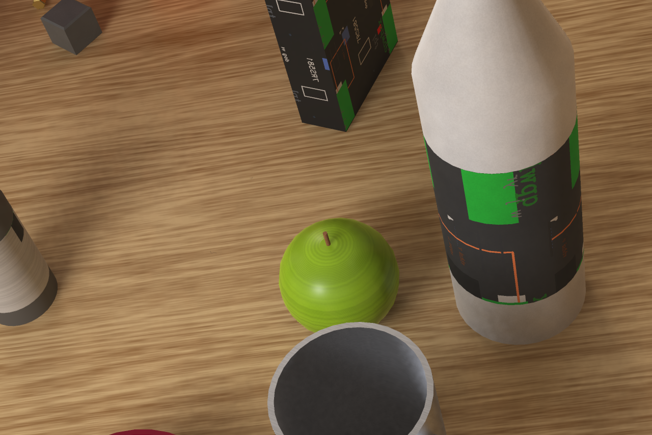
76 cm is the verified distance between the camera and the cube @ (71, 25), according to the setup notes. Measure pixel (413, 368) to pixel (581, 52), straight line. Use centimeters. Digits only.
27.8

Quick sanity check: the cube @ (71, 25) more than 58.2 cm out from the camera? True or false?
True

